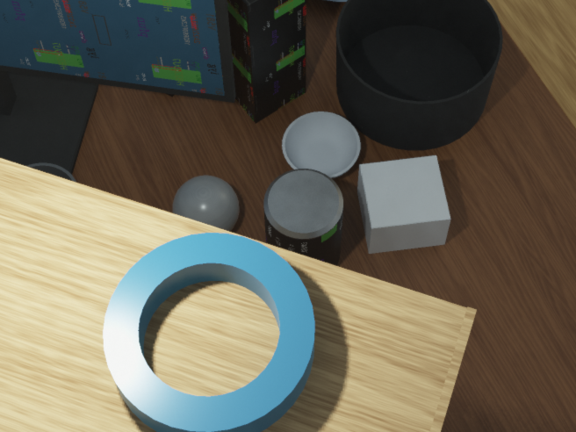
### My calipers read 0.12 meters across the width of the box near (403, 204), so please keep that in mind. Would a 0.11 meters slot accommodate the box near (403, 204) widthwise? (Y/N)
N.

